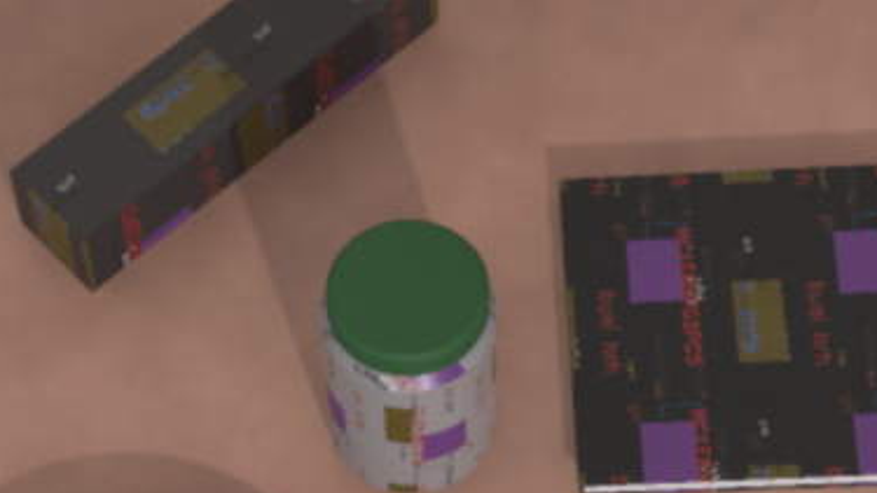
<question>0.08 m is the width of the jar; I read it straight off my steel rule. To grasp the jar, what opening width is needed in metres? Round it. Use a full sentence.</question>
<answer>Width-wise, the jar comes in at 0.08 m.</answer>
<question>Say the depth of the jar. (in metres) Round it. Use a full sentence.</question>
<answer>Seen from the camera, the jar lies at a depth of 1.5 m.</answer>
